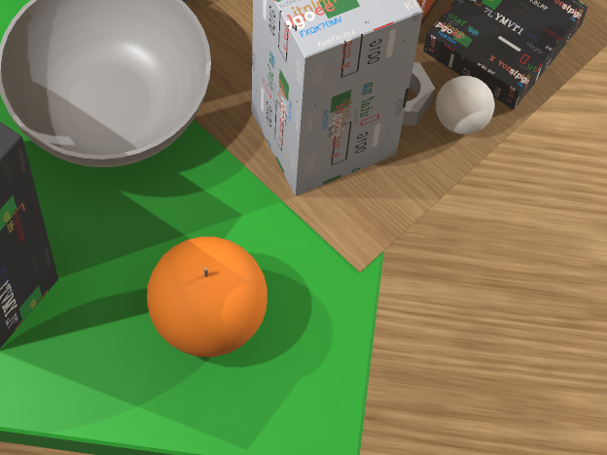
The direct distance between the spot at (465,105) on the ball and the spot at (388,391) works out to 31.9 inches.
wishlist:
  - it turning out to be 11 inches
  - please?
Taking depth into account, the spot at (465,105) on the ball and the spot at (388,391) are 31.9 inches apart.
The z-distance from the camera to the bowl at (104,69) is 45.6 inches.
